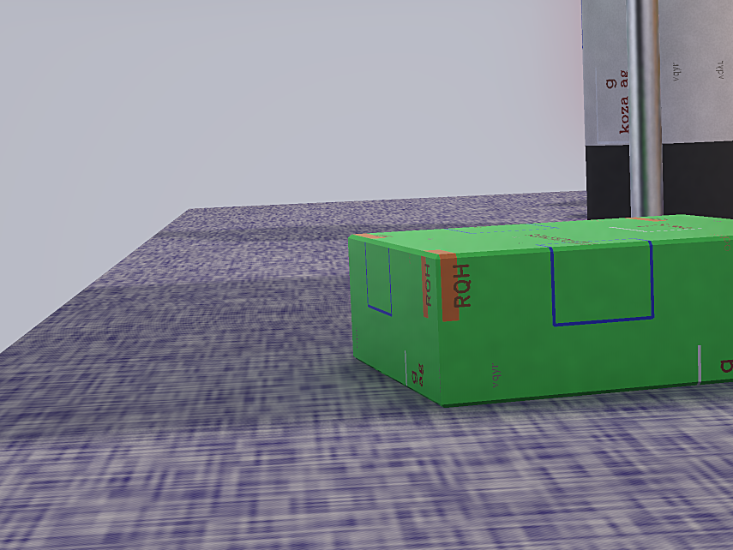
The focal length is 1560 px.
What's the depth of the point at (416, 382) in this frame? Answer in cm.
30.1 cm
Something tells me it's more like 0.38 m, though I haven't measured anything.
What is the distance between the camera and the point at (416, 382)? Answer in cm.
30.1 cm
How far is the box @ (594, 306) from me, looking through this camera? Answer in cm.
29.1 cm
